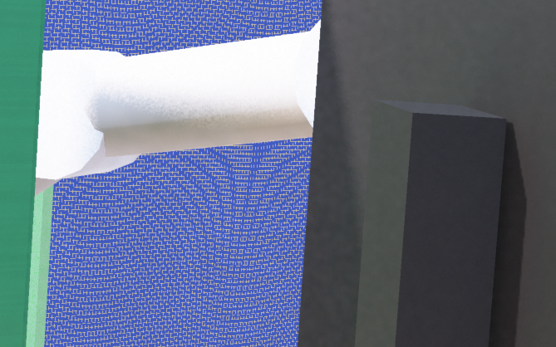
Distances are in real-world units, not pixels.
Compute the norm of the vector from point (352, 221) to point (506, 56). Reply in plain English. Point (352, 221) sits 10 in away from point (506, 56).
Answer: A straight line from point (352, 221) to point (506, 56) would be 10 in long.
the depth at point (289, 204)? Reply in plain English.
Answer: In camera coordinates, point (289, 204) has a depth of 238.3 in.
